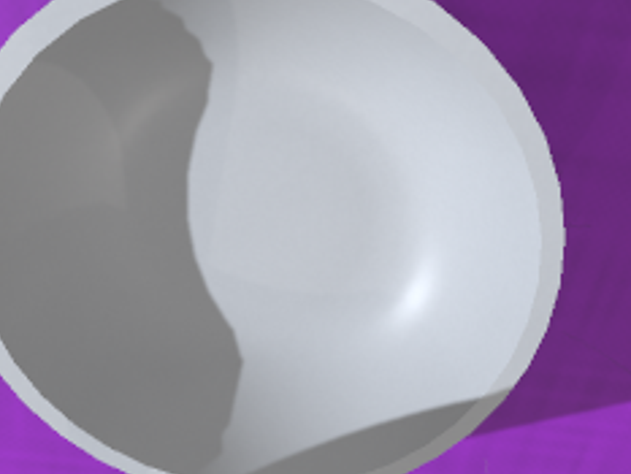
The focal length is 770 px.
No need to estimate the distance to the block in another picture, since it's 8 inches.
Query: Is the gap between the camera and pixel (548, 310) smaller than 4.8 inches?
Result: yes
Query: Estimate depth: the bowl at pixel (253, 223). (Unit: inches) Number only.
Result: 4.7
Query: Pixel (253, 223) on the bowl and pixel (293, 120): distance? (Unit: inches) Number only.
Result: 0.7
